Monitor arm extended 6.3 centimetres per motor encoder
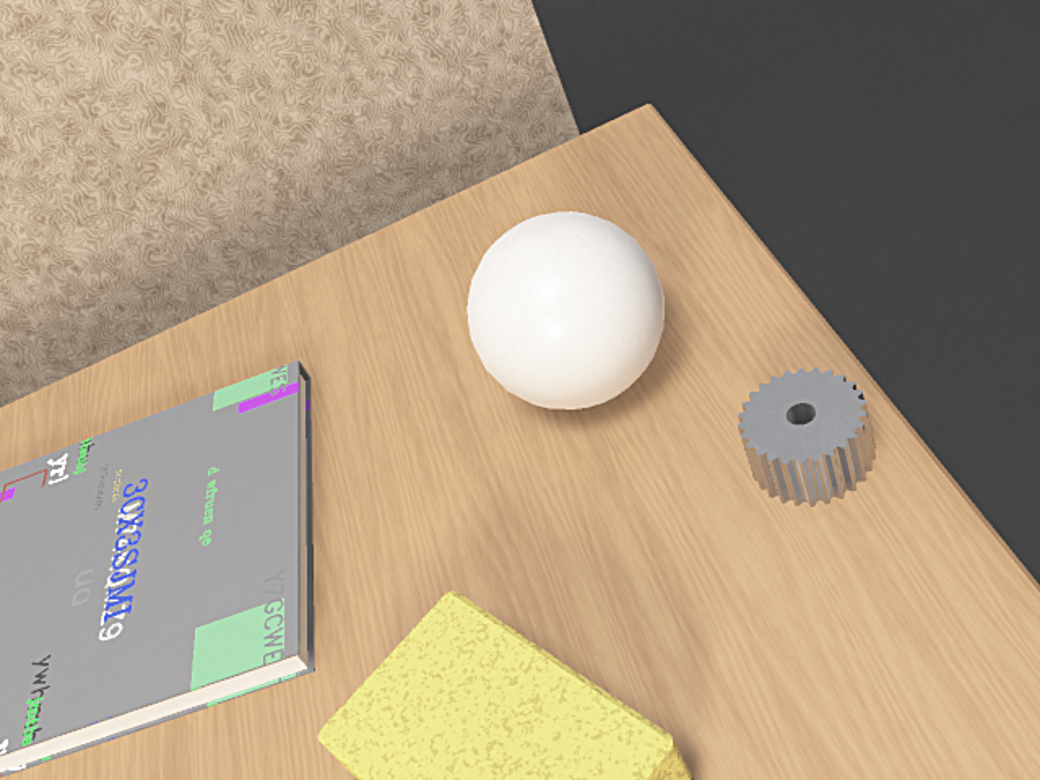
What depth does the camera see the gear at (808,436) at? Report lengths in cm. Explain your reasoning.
Actual size ≈ 3.7 cm
Edge pixels: (744, 450), (870, 425)
Size in the image = √((870 - 744)² + (450 - 425)²) = 128 px
Focal length ≈ 1160 px
Distance = focal length × actual size / size in the image = 1160 × 3.7 / 128 = 33.5 cm
